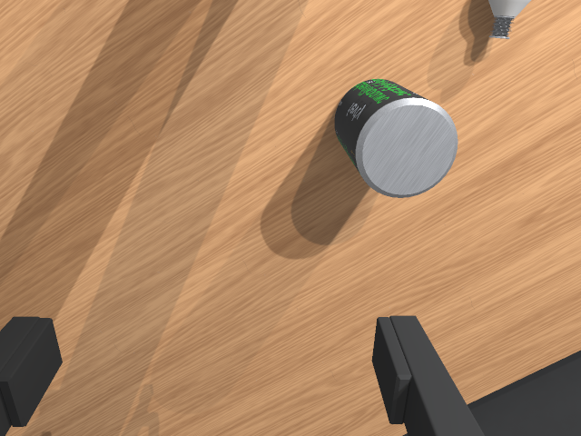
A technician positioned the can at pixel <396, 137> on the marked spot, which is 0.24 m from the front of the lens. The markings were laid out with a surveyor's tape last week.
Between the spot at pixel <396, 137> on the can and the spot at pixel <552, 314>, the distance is 0.256 m.
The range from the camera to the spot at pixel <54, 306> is 0.36 m.
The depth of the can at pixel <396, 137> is 0.24 m.
